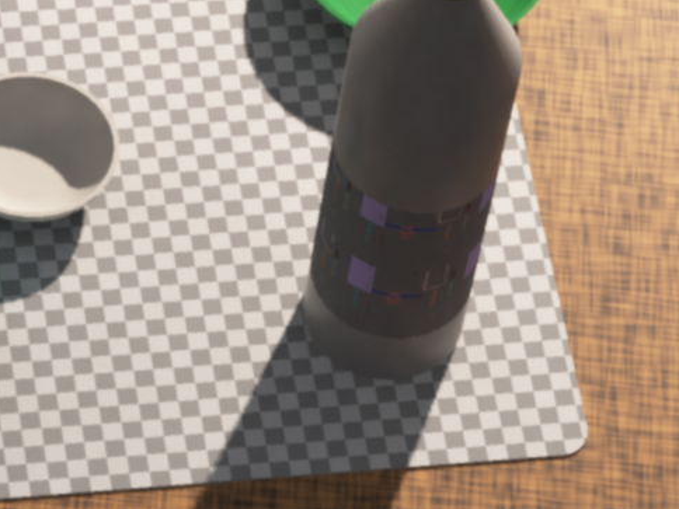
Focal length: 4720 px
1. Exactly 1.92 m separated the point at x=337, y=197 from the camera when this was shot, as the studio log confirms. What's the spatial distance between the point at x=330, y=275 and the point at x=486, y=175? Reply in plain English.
It comes to 0.1 m.
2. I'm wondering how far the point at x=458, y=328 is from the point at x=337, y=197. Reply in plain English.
Straight line: 0.11 m.
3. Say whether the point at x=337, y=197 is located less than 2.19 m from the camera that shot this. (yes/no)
yes
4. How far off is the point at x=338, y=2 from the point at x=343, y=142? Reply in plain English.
I get 0.22 m.
